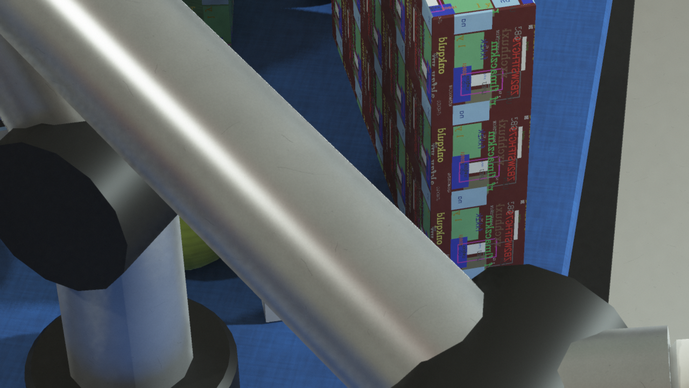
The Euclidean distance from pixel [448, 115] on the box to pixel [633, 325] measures 129.3 cm.
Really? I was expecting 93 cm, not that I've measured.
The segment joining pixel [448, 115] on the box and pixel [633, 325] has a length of 129.3 cm.
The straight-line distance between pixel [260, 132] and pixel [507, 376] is 14.9 cm.
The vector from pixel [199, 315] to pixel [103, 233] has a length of 16.7 cm.
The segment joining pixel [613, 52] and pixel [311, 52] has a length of 41 cm.
